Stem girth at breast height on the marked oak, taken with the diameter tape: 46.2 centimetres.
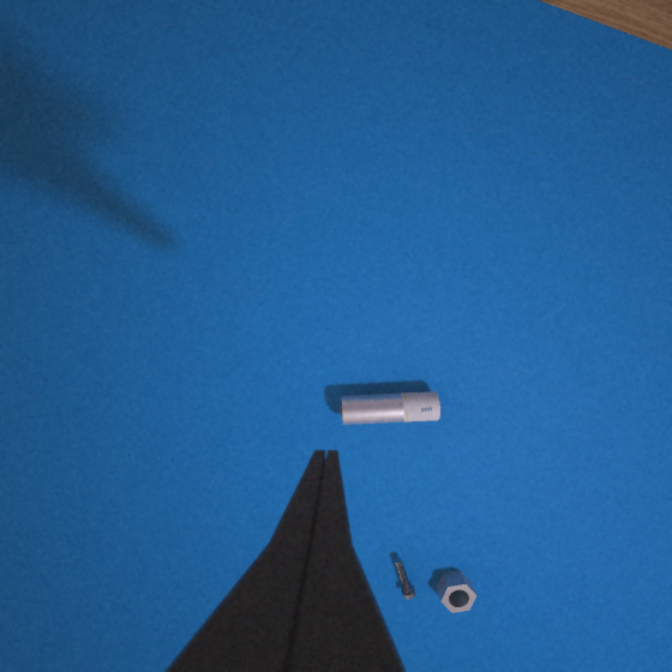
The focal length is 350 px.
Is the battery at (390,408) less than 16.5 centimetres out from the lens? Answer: No.
